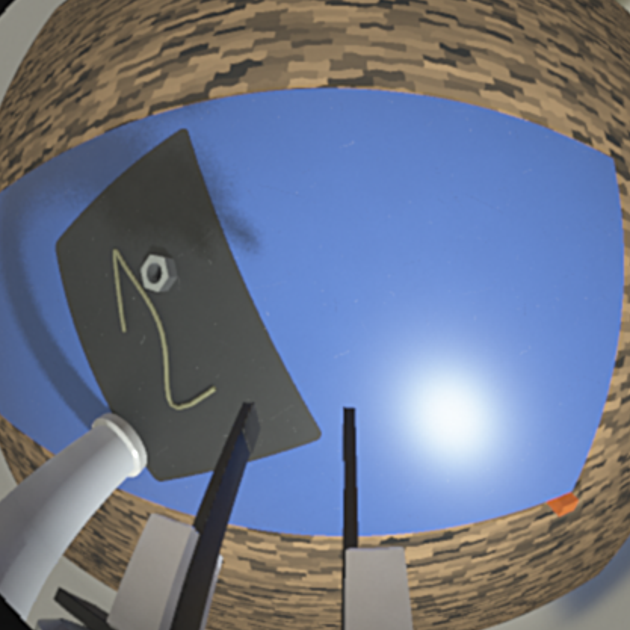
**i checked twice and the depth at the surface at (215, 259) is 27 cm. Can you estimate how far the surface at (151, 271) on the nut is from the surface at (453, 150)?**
34.8 cm.

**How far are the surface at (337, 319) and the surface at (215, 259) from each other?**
13.8 cm.

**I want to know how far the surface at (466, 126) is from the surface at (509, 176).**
7.4 cm.

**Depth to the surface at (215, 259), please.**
27 cm.

